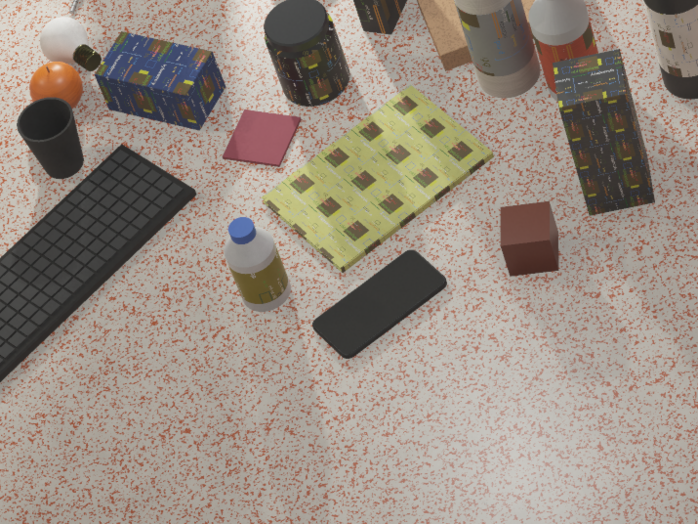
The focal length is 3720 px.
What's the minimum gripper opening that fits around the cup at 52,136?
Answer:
0.06 m
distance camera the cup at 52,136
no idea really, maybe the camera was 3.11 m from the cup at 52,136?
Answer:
4.52 m
